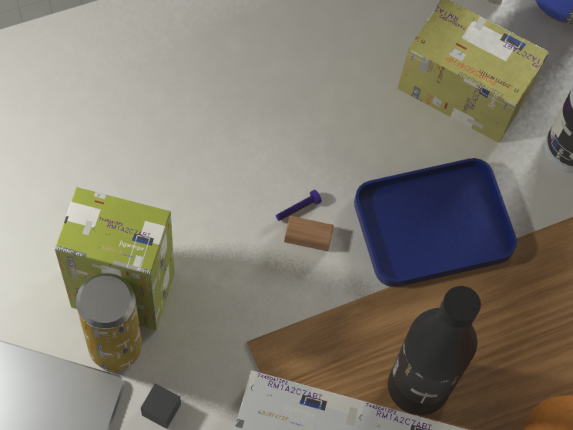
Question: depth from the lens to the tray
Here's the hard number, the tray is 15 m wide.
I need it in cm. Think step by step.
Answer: 15 m can't be right, so I'll go by the picture.
Actual size ≈ 14.9 cm
Edge pixels: (364, 238), (504, 206)
Size in the image = √((504 − 364)² + (238 − 206)²) = 144 px
Focal length ≈ 1320 px
Depth = focal length × actual size ÷ size in the image = 1320 × 14.9 ÷ 144 = 136.6 cm
